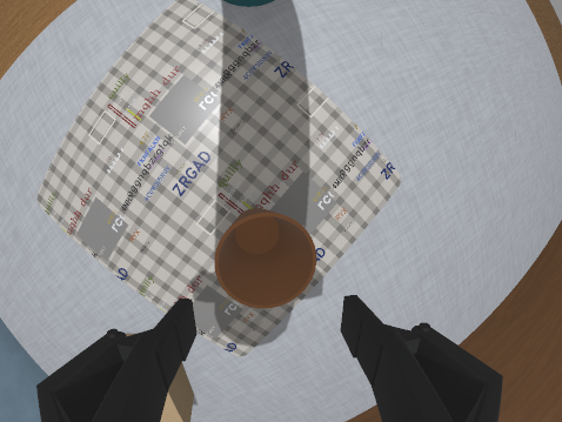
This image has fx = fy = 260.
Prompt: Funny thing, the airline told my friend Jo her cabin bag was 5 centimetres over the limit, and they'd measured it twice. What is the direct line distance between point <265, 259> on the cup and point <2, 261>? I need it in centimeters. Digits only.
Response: 42

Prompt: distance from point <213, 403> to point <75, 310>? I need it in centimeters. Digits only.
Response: 26

